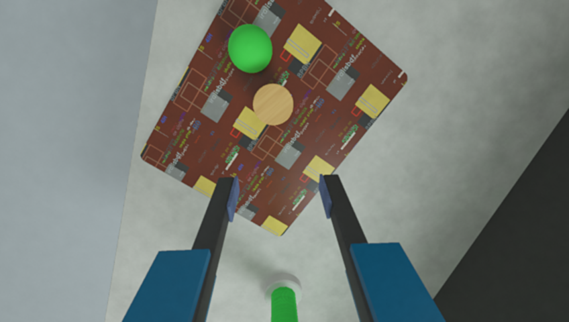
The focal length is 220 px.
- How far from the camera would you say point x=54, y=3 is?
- 87.3 cm
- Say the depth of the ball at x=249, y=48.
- 31.1 cm
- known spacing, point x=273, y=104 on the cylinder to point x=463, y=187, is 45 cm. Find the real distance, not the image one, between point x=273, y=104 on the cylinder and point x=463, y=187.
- 45 cm
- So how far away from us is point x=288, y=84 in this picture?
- 39 cm
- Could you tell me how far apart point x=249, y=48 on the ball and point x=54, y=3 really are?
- 112.1 cm
